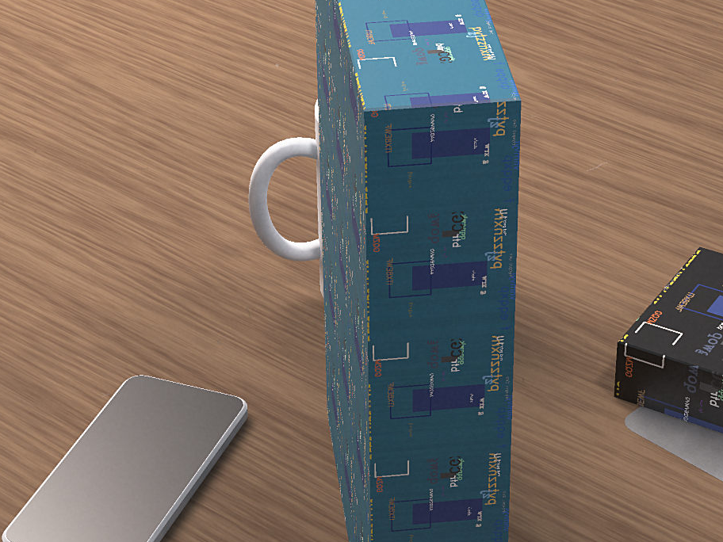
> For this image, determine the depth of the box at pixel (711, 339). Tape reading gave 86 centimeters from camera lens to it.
86 centimeters.
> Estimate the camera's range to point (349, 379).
74.2 centimeters.
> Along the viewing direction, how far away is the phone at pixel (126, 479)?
82.7 centimeters.
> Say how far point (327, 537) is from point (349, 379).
9 centimeters.
